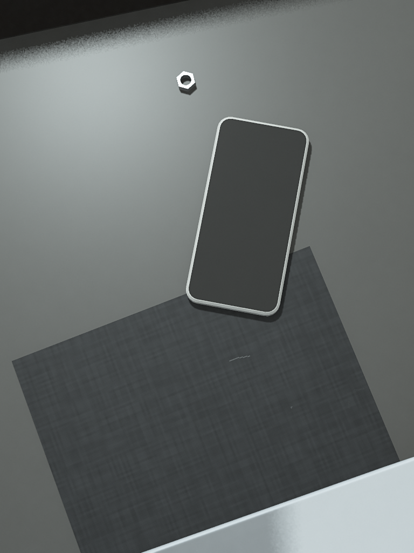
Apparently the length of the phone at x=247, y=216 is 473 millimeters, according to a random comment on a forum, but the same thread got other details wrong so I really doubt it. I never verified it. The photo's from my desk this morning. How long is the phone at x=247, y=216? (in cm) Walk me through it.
Distance: about 90.3 cm
Edge pixels: (230, 309), (264, 122)
Apparent size = sqrt((264 - 230)^2 + (309 - 122)^2) = 190 px
Focal length: about 1190 px
Real size = distance * apparent size / focal length = 90.3 * 190 / 1190 = 14.4 cm
